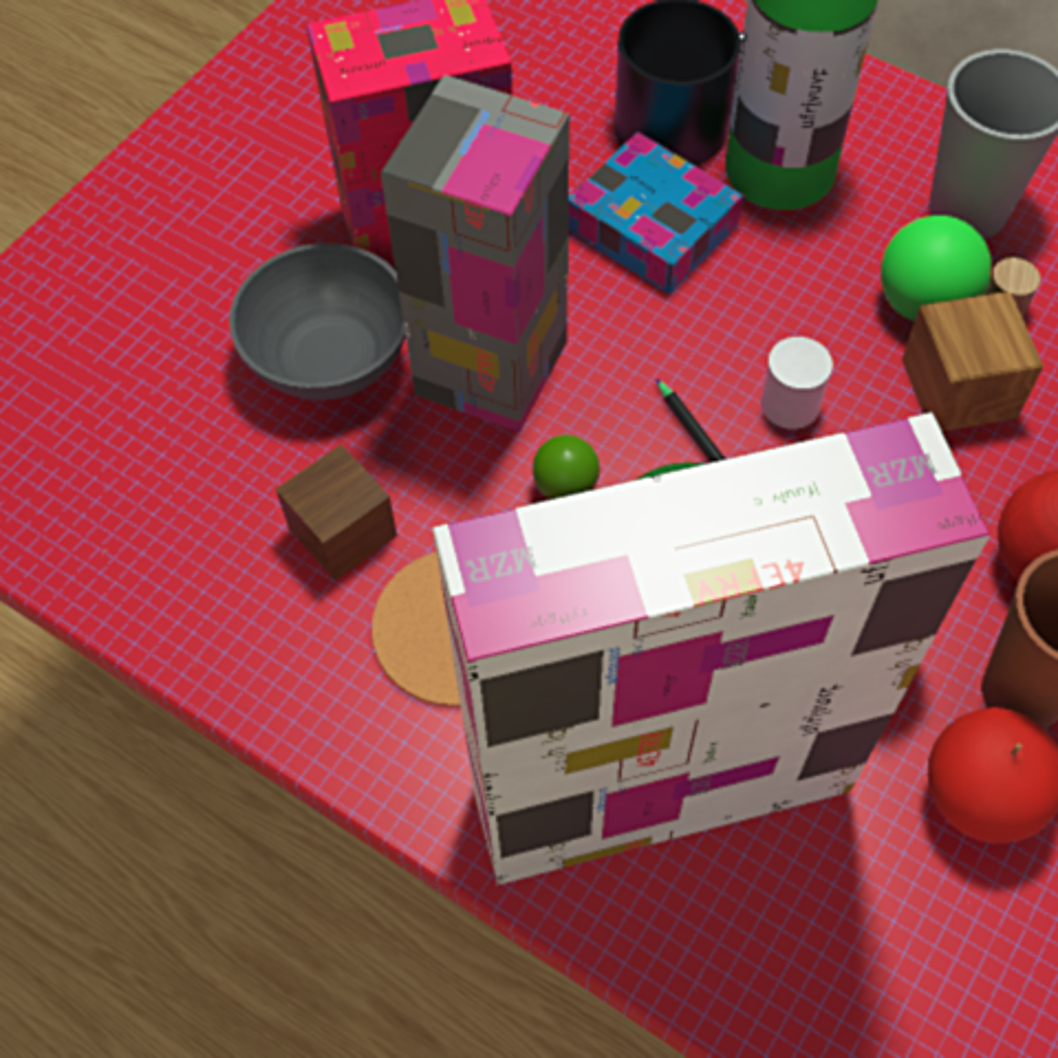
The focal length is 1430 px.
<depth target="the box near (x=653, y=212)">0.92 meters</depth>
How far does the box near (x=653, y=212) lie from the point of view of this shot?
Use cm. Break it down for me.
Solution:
Distance = 92.0 cm (as stated)
No estimate is needed, so the answer is 92.0 cm.
